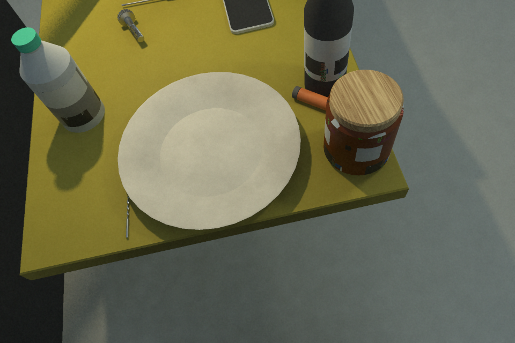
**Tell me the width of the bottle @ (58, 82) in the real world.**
0.067 meters.

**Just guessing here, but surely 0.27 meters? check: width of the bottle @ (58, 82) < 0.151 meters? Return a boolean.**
True

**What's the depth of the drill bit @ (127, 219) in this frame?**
0.561 meters.

